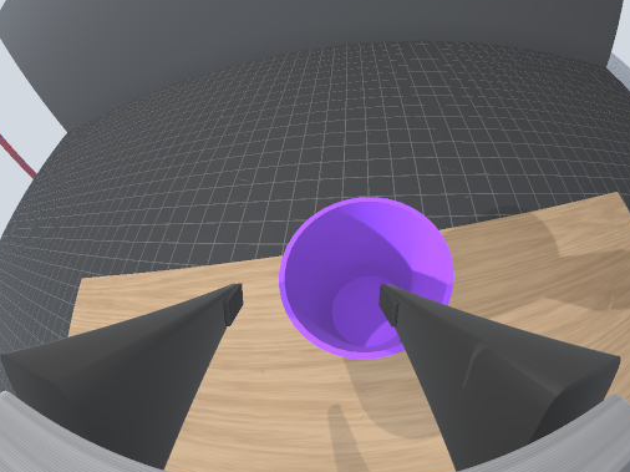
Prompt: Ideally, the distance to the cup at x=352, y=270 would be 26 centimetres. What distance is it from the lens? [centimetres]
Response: Around 19.9 centimetres.

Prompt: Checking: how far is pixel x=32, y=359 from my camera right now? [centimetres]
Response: It's roughly 2.7 centimetres from the lens.

